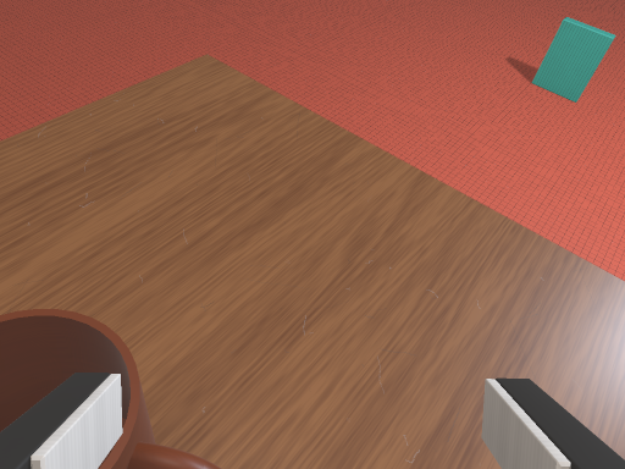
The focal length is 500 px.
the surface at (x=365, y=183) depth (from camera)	15.1 in
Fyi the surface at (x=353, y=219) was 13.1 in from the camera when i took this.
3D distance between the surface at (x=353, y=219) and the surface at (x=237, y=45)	80.7 in
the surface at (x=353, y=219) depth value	13.1 in
